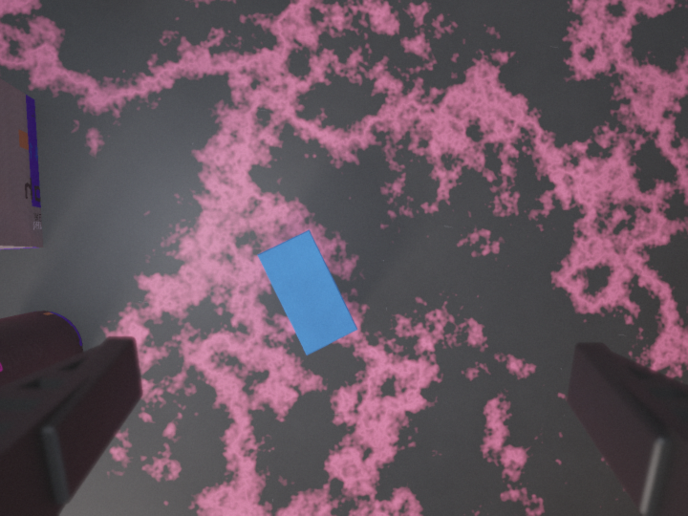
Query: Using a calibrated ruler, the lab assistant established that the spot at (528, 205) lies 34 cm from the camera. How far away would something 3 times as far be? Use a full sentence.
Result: It works out to 102 cm.
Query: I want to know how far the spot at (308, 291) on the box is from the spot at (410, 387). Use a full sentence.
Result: Taking depth into account, the spot at (308, 291) on the box and the spot at (410, 387) are 10 cm apart.
